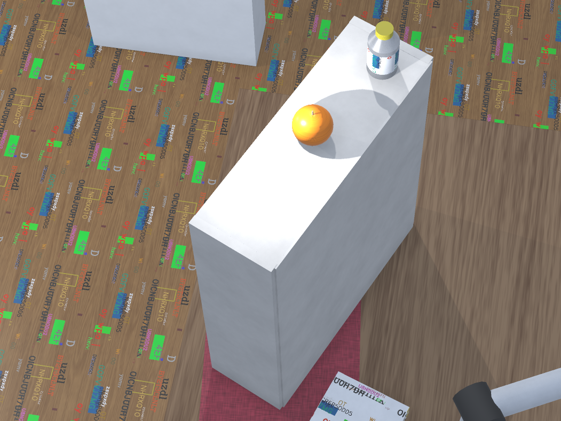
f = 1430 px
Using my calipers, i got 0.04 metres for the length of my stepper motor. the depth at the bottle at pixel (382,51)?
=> approx. 2.4 metres
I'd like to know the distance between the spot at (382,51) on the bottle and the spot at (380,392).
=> approx. 0.74 metres
